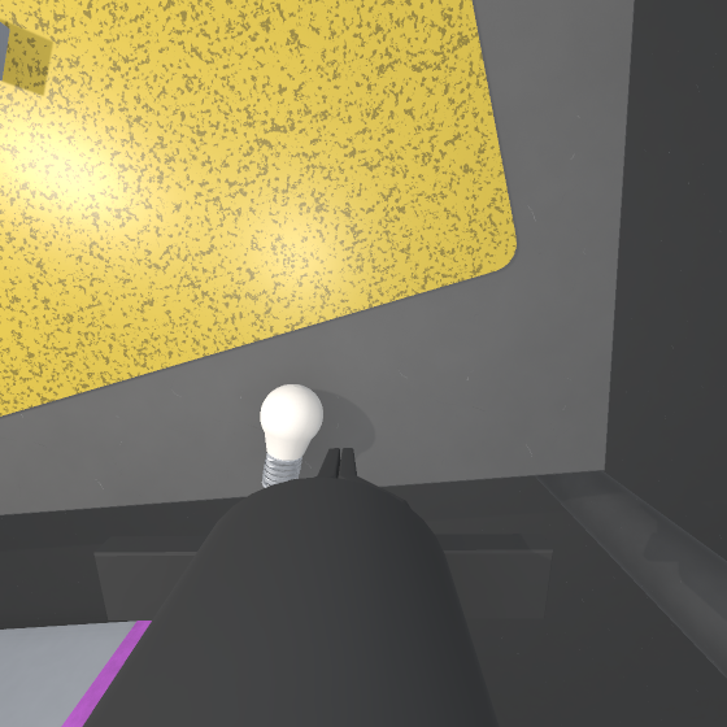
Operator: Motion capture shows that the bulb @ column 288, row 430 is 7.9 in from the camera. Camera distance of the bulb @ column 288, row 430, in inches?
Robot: 7.9
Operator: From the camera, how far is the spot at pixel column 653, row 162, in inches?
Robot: 31.1
